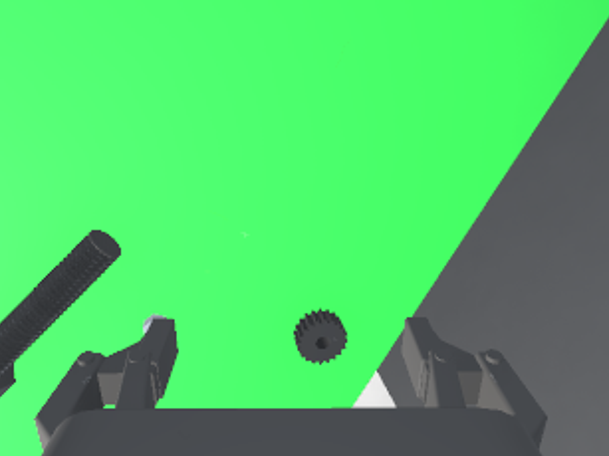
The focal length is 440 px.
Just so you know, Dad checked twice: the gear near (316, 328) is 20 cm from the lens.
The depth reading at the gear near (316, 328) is 20 cm.
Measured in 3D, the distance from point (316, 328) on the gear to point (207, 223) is 6.7 cm.
